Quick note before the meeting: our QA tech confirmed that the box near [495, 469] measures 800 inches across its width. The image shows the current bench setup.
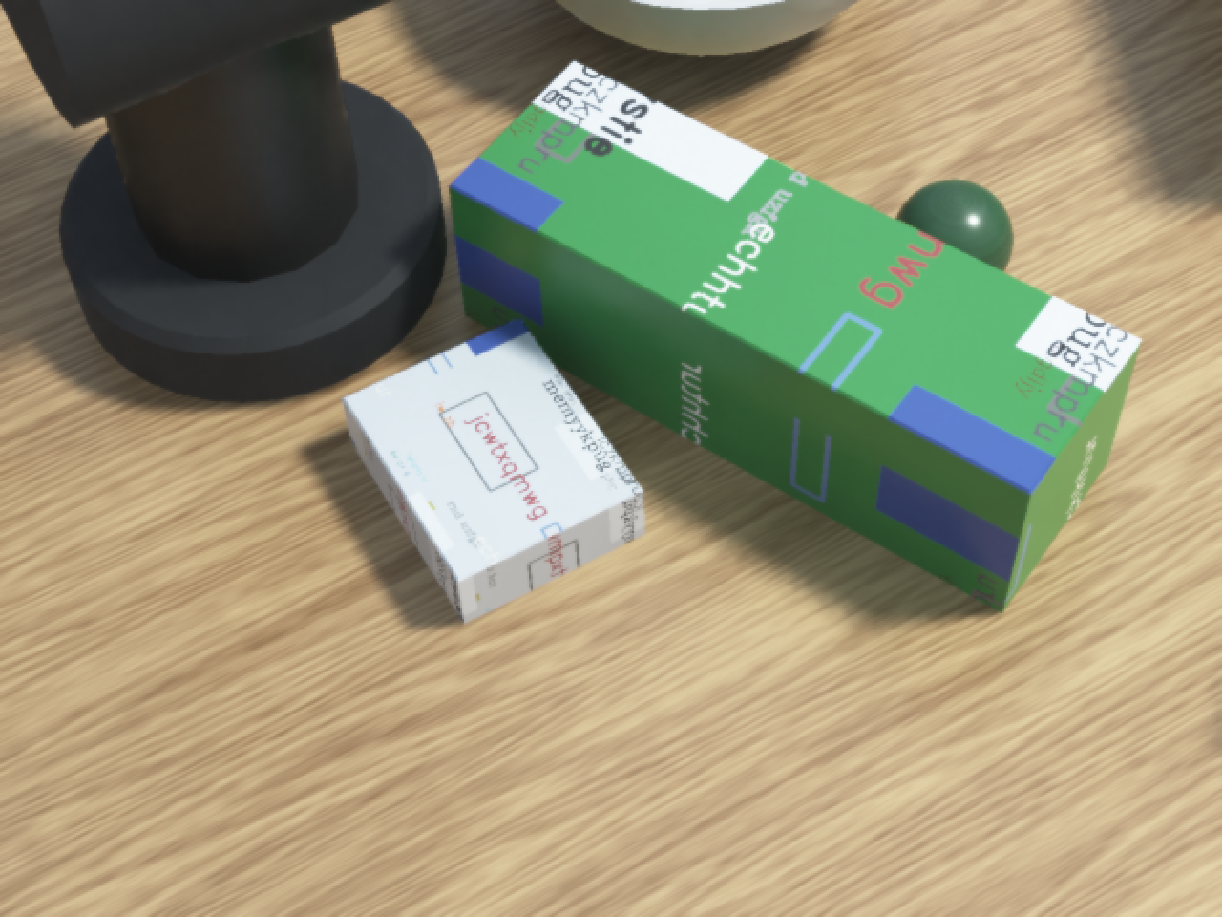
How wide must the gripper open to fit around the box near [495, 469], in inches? It looks closer to 2.8 inches, so I'd double-check that 800 inches.
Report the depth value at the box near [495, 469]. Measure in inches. Approx. 27.4 inches
